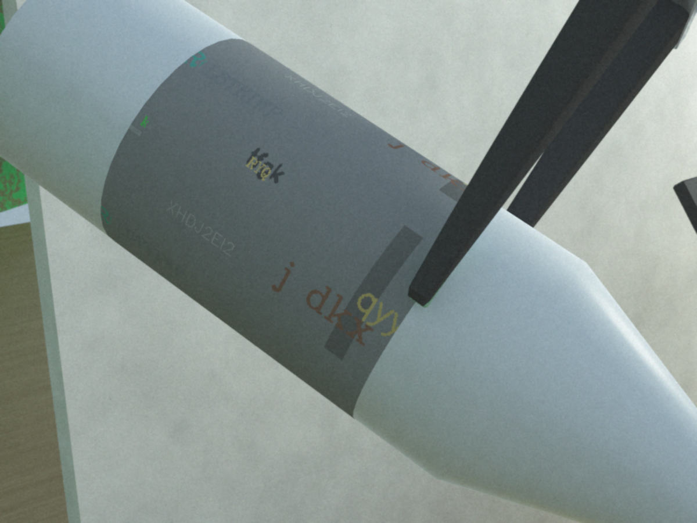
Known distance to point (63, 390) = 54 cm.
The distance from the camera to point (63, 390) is 54 cm.
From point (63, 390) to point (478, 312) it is 38.3 cm.
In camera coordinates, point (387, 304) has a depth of 21.6 cm.
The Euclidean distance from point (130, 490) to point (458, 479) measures 39.3 cm.
